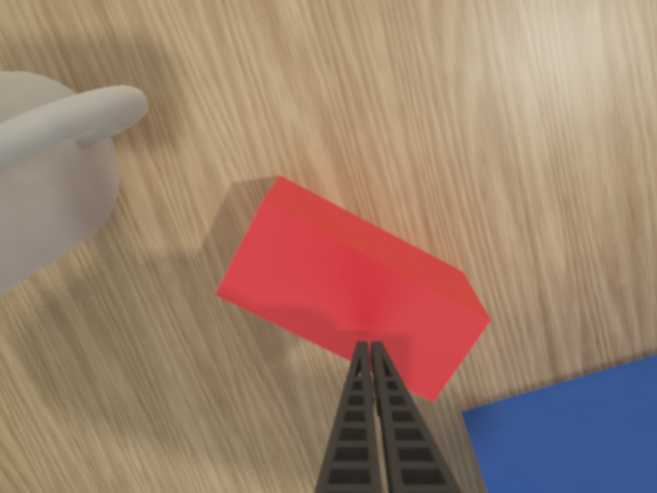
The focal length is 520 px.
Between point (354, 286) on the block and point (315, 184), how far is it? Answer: 5.4 centimetres
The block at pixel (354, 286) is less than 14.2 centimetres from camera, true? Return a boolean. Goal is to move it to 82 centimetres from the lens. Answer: false
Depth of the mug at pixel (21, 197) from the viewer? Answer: 14.8 centimetres
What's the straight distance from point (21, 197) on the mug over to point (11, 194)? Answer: 0.4 centimetres
